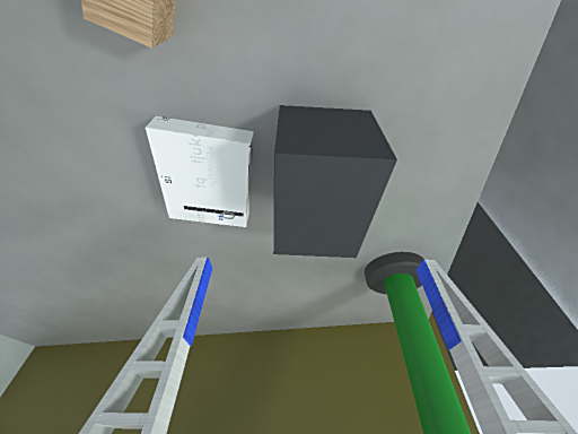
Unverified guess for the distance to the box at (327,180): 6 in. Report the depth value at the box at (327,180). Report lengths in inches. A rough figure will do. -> 7 in
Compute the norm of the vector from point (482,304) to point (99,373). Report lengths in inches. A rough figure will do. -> 101 in
